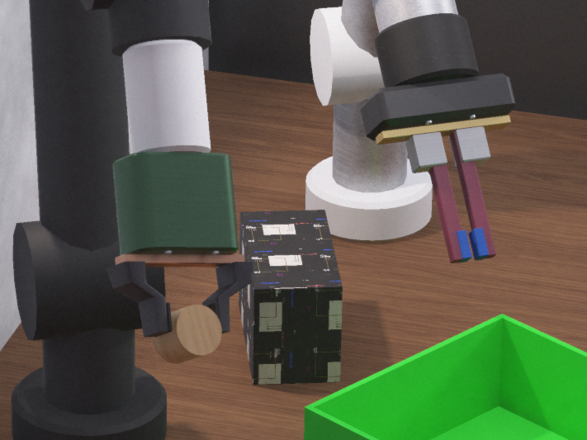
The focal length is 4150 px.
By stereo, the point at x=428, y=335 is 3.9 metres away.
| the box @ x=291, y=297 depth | 3.8 metres |
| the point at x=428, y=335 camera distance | 3.9 metres |
